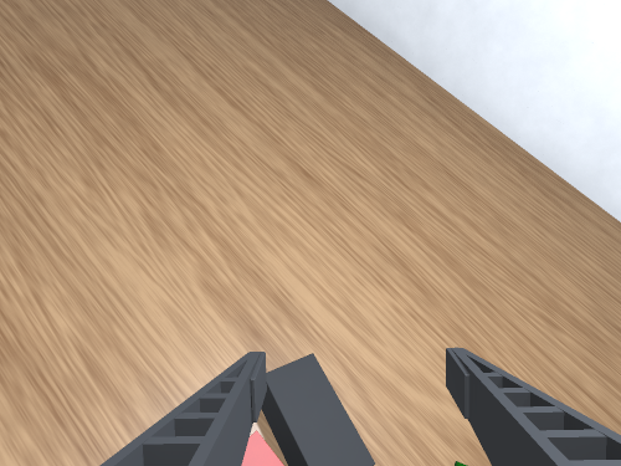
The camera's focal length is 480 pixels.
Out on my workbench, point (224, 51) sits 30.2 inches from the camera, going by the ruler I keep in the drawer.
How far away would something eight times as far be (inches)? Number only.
241.6
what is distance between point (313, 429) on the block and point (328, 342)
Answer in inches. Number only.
4.3
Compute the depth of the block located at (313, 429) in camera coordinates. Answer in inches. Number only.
14.9
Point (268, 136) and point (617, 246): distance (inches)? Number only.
22.4
